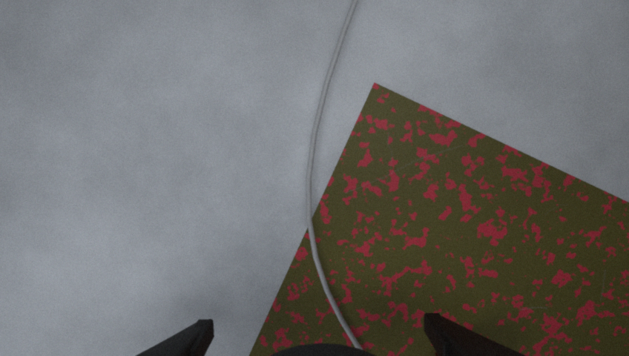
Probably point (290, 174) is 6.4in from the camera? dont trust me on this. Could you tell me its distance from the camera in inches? 7.7in
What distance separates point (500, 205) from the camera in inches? 7.9in
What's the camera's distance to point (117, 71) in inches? 7.4in
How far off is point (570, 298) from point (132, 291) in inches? 10.4in
